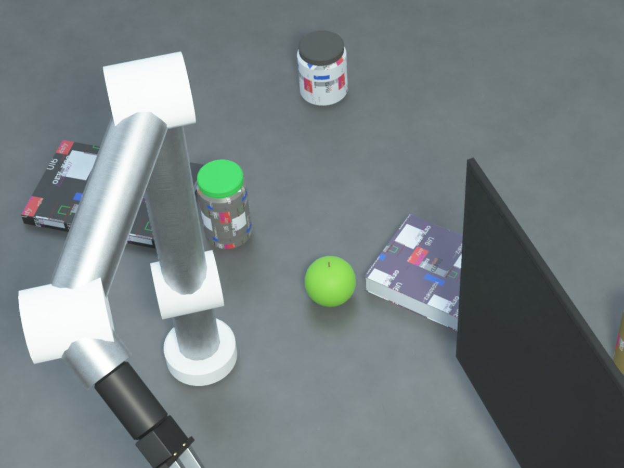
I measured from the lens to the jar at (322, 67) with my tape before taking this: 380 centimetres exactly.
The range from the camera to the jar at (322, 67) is 380 centimetres.
